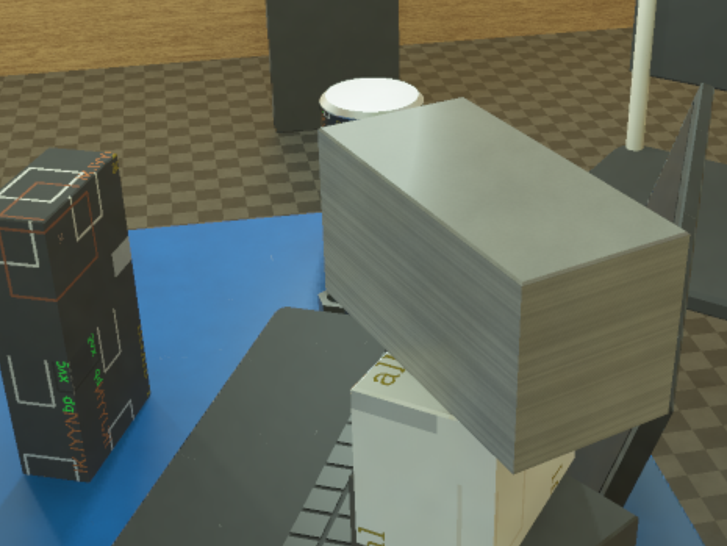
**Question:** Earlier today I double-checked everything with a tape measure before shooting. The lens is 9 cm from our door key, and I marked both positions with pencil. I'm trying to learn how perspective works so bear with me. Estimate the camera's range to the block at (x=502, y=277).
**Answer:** 26.3 cm

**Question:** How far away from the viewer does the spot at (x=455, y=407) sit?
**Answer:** 30.1 cm

